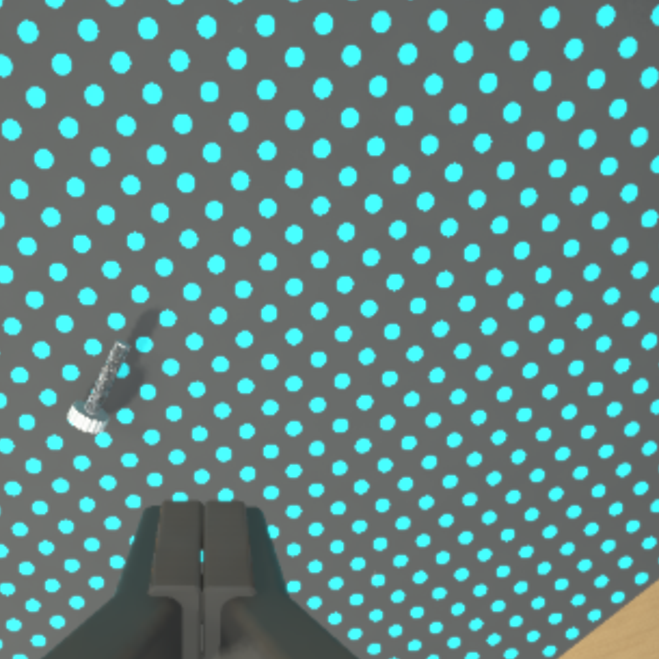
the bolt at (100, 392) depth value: 19 centimeters
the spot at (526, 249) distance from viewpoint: 23 centimeters
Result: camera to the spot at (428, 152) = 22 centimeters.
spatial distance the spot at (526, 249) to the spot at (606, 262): 3 centimeters
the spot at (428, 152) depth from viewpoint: 22 centimeters
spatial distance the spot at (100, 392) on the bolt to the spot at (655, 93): 23 centimeters
